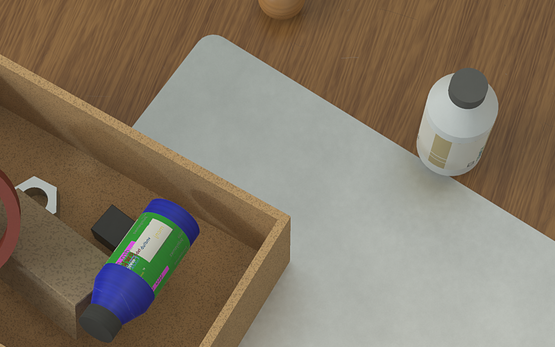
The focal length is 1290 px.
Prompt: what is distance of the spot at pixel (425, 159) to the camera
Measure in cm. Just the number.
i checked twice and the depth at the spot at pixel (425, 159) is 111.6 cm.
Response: 111.6

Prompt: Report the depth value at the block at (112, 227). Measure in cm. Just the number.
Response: 107.5

